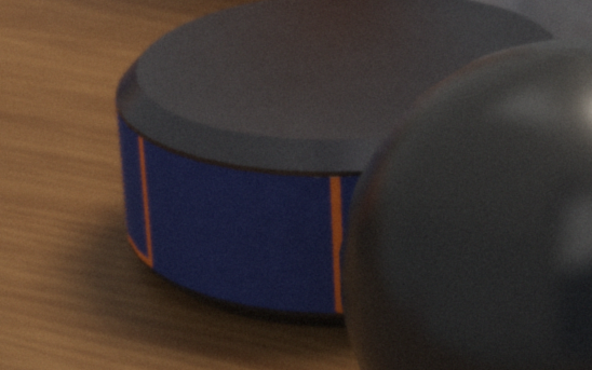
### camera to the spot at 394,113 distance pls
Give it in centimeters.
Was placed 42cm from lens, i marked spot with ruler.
42 cm

